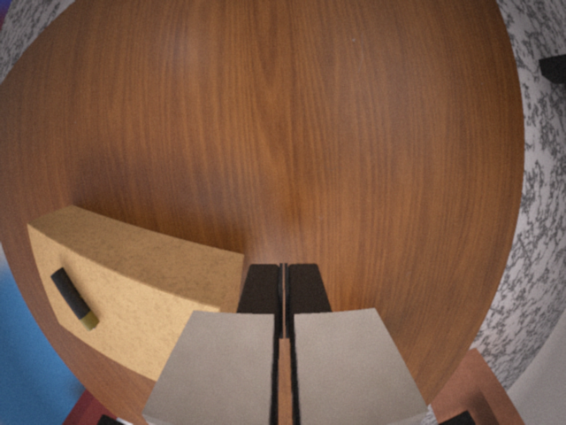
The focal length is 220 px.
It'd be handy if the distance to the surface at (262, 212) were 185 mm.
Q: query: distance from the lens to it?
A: Around 150 mm.
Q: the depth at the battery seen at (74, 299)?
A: Around 101 mm.
